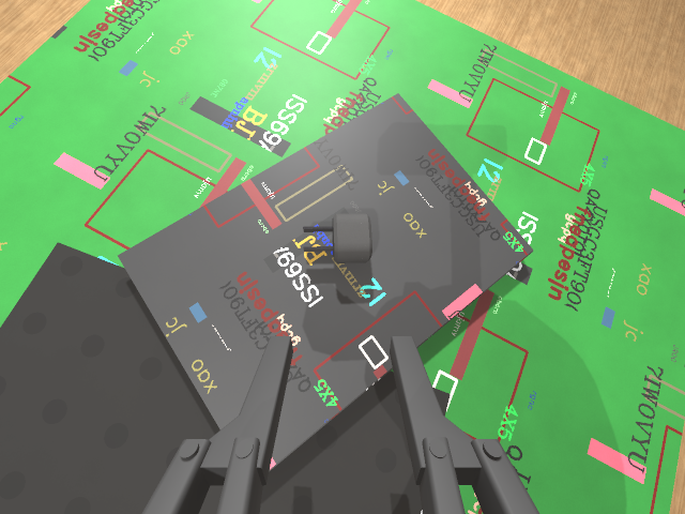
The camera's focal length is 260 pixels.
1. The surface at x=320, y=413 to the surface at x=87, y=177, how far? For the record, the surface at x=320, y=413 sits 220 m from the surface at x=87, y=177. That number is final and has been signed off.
Roughly 224 millimeters. The 220 m figure must have the wrong number or unit.
